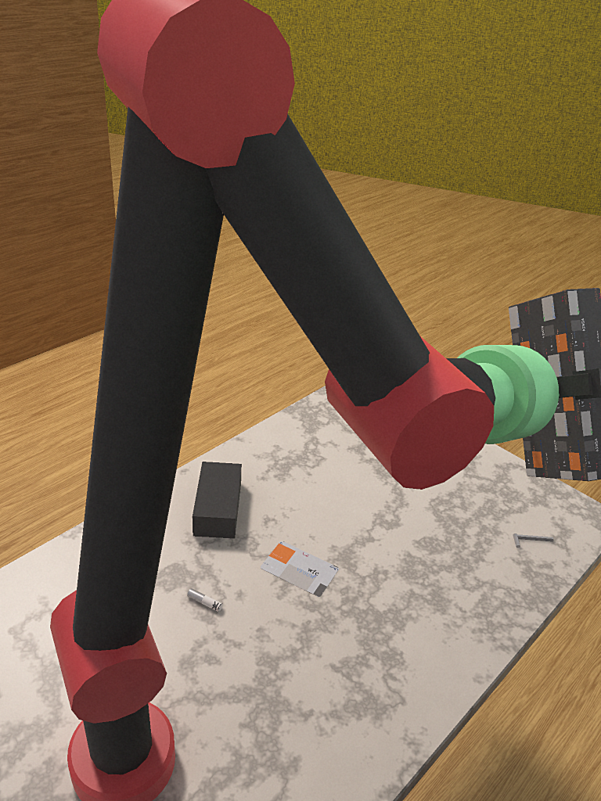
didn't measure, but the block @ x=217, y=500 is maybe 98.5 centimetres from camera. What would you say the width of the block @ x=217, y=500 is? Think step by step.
Distance ≈ 94.2 cm
Edges: (196, 497), (238, 502)
Size in pixels = √((238 - 196)² + (502 - 497)²) = 42 px
Focal length ≈ 720 px
Real size = distance · size in pixels / focal length = 94.2 · 42 / 720 = 5.5 cm
